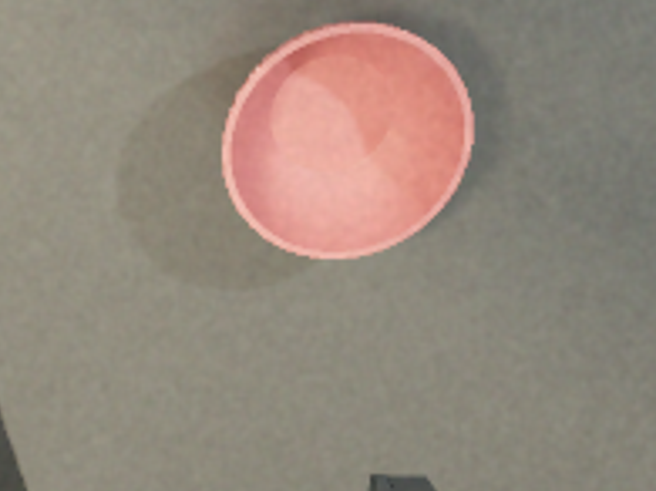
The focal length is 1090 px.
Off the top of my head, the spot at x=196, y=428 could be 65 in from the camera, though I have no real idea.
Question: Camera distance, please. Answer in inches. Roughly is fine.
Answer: About 20 in.

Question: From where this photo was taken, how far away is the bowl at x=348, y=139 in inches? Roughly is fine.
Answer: About 18 in.

